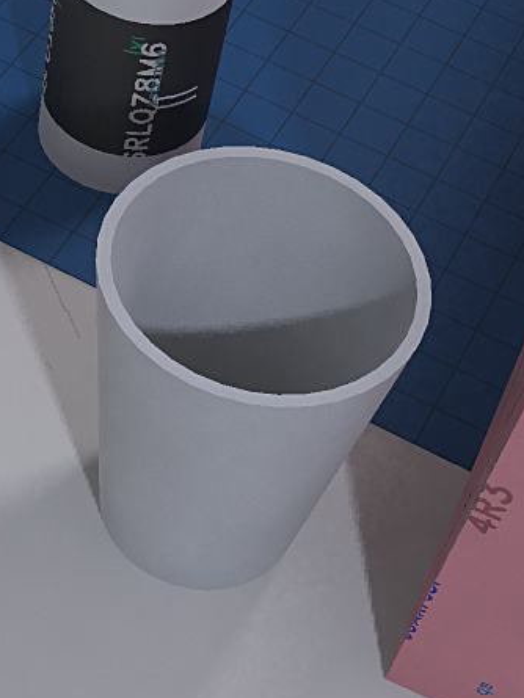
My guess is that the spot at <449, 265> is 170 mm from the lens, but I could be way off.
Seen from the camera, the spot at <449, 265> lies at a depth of 505 mm.
